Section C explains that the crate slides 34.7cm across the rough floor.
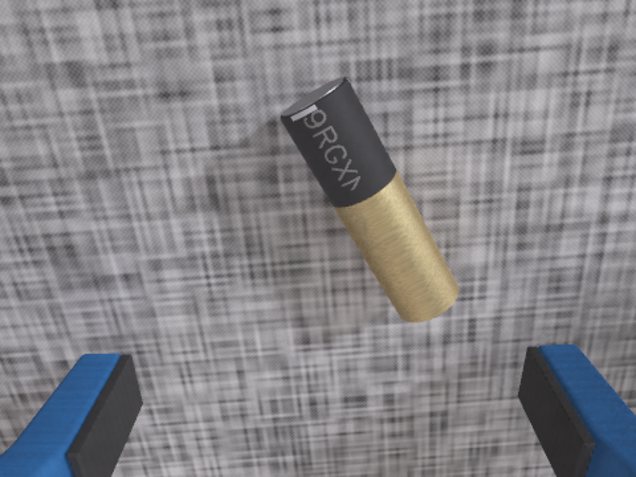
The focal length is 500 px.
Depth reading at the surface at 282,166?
10.4cm
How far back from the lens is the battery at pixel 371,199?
9.2cm
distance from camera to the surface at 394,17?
9.2cm
